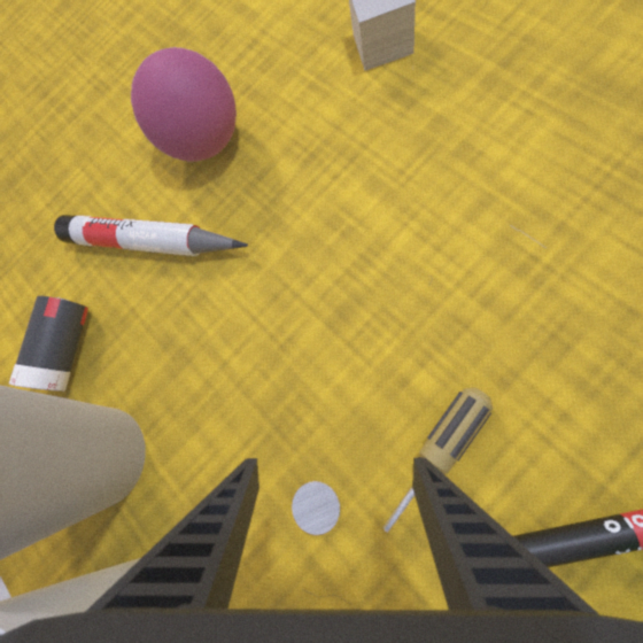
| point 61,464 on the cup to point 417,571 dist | 15.3cm |
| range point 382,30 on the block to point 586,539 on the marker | 26.4cm |
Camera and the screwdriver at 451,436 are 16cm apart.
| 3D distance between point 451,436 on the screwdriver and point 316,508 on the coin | 7cm |
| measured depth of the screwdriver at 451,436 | 16cm |
